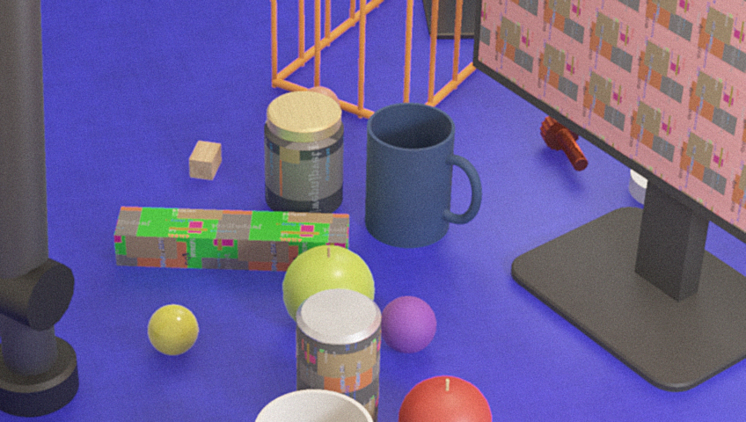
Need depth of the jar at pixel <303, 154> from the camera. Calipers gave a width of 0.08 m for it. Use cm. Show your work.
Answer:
Physical span: about 8.0 cm (from the question)
Opposite edges: (264, 152), (343, 152)
Span in the image = 343 - 264 = 79 px
Focal length: about 1760 px
Depth = focal length * physical span / span in the image = 1760 * 8.0 / 79 = 178.2 cm
